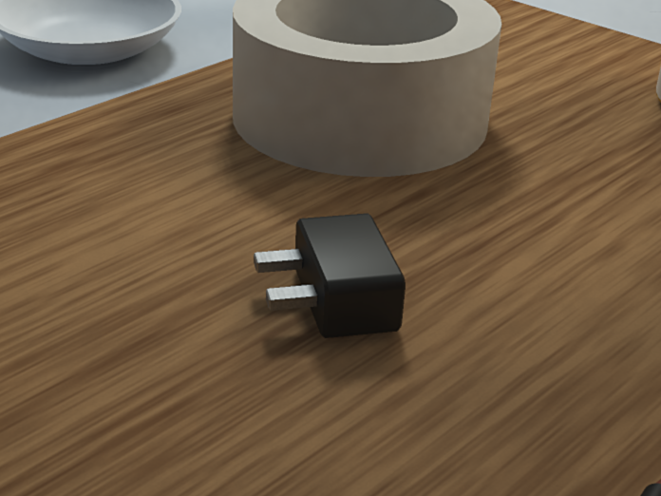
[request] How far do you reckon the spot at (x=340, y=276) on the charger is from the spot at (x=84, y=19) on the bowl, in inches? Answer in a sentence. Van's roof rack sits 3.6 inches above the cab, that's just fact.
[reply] In the real scene, the spot at (x=340, y=276) on the charger and the spot at (x=84, y=19) on the bowl are separated by 11.6 inches, point to point.
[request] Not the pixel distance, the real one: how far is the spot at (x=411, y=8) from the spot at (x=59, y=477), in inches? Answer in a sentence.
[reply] The 3D distance between the spot at (x=411, y=8) and the spot at (x=59, y=477) comes to 11.3 inches.
